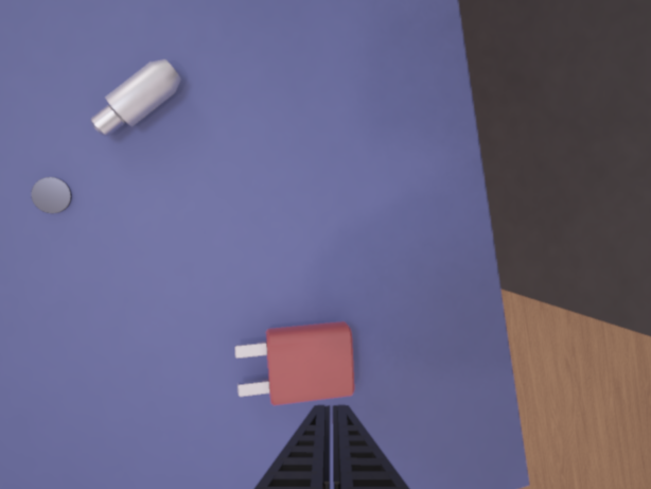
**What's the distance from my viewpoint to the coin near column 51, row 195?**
It's about 9.2 inches away.

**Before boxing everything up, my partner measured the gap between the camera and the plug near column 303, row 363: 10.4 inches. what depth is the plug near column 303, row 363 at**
10.4 inches.

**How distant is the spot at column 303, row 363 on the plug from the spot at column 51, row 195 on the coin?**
It comes to 6.7 inches.

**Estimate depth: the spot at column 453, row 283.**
That's 11.9 inches.

